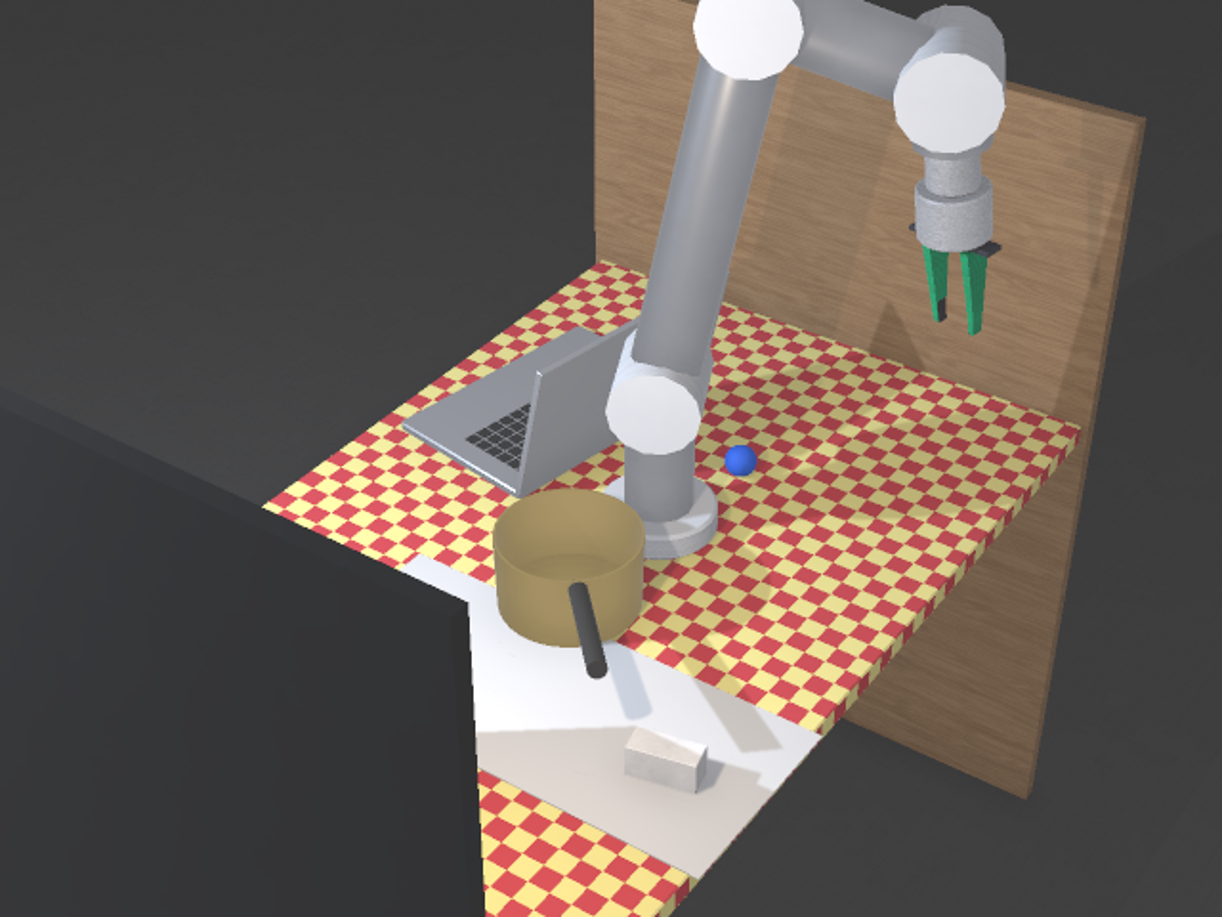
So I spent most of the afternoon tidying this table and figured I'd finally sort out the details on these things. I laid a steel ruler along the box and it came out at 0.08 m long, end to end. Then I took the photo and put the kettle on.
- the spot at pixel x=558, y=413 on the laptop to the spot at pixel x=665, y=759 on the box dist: 0.49 m
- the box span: 0.08 m
